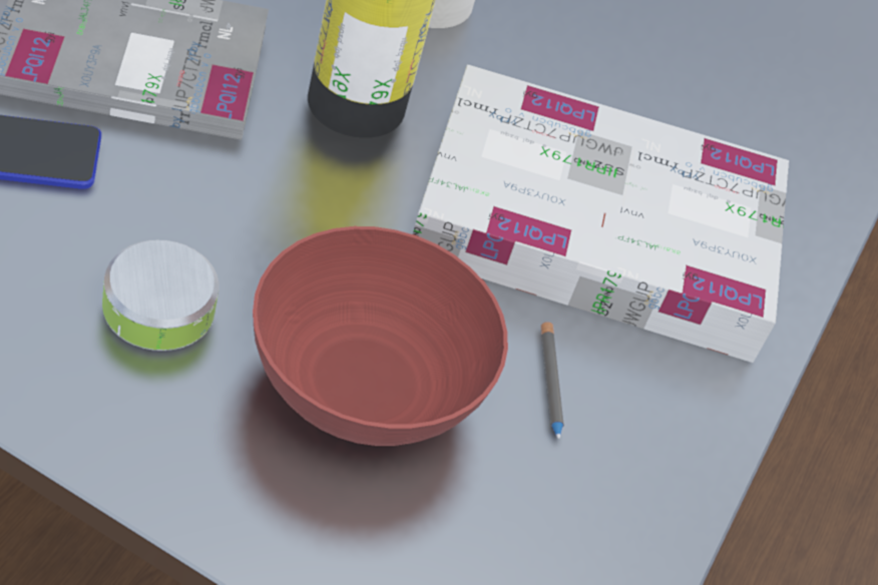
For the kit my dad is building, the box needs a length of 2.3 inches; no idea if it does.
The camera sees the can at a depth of 45 inches.
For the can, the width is 3.3 inches.
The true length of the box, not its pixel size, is 11.2 inches.
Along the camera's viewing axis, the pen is 46.4 inches out.
